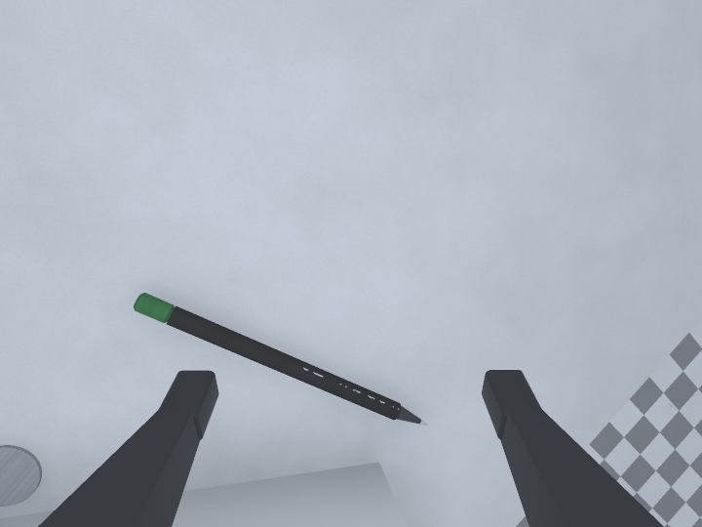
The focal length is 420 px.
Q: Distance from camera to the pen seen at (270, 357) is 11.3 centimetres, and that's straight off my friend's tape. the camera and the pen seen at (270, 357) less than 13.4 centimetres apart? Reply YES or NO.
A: YES
